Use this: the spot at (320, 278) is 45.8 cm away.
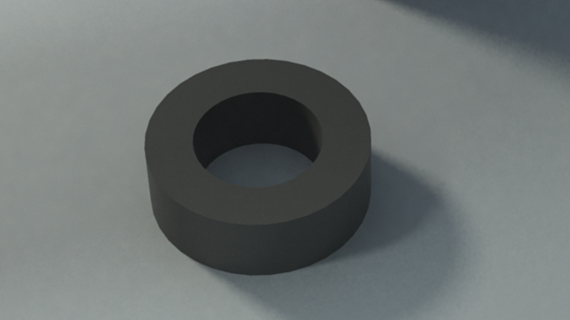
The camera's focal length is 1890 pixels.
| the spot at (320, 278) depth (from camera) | 45.8 cm. |
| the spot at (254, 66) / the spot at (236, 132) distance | 1.8 cm. |
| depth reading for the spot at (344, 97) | 47.2 cm. |
